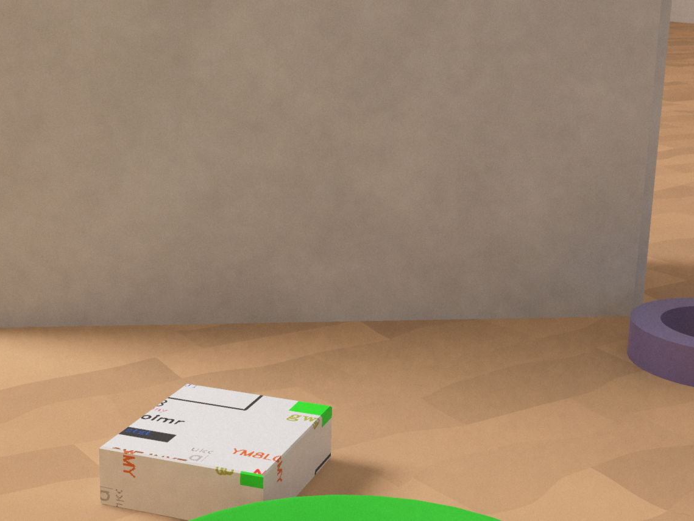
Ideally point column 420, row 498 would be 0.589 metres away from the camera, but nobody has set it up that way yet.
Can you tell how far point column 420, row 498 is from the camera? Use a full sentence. The range from the camera to point column 420, row 498 is 0.547 metres.
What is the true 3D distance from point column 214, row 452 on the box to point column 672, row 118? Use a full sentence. Going straight from point column 214, row 452 on the box to point column 672, row 118 covers 1.467 metres.
